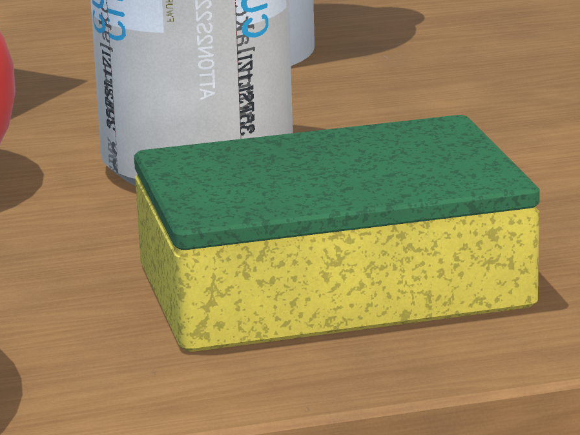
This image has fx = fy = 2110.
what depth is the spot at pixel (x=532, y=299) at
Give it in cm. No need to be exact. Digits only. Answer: 63
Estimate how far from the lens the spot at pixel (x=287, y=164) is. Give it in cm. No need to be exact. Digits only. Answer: 64
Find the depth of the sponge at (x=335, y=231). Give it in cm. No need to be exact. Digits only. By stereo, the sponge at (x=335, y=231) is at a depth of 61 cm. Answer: 61
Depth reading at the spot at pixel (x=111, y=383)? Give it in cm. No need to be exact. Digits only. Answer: 60
